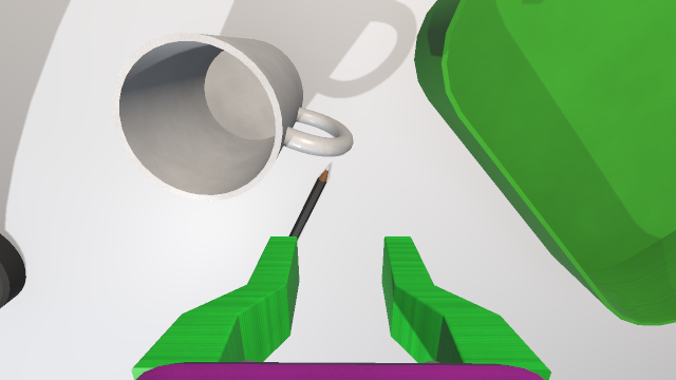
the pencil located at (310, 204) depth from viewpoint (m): 0.282
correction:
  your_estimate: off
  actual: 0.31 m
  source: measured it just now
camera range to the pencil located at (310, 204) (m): 0.31
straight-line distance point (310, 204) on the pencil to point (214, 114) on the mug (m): 0.108
